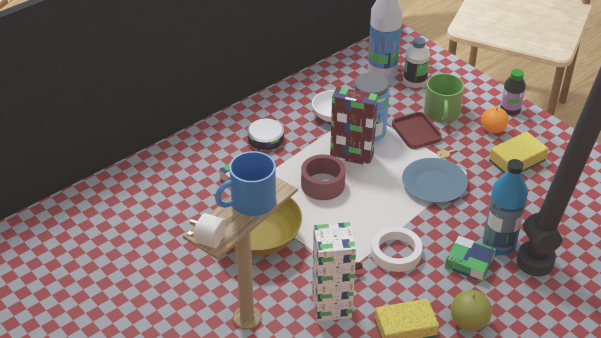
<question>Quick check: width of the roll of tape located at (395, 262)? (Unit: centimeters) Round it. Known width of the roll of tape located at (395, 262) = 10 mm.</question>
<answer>That 10 mm doesn't fit this picture. I'd estimate 10 centimetres.</answer>
